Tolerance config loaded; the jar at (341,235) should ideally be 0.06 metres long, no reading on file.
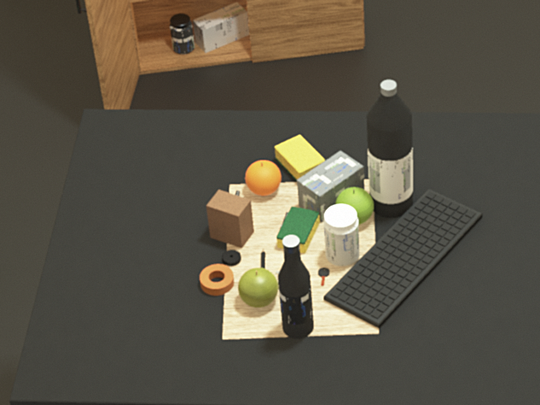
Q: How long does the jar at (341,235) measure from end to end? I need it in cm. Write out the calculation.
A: Distance from the camera: about 323.6 cm
Endpoints: (339, 204), (343, 265)
Apparent size = sqrt((343 - 339)^2 + (265 - 204)^2) = 61 px
Focal length: about 1680 px
Physical size = distance from the camera * apparent size / focal length = 323.6 * 61 / 1680 = 11.7 cm
